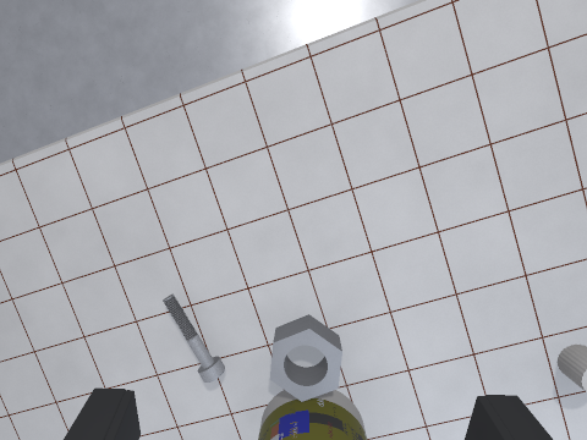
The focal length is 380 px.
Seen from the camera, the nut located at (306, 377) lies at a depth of 22.7 cm.
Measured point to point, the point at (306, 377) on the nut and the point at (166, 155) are 15.4 cm apart.
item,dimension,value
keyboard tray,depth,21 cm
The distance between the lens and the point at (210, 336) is 23.7 cm.
